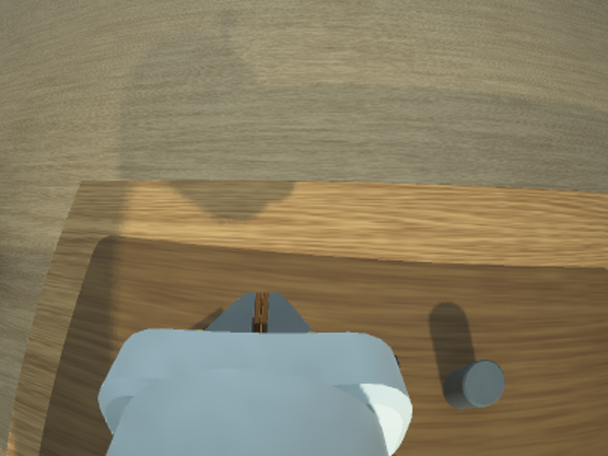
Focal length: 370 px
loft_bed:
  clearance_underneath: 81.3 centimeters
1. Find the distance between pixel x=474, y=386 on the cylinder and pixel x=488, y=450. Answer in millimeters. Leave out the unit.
69
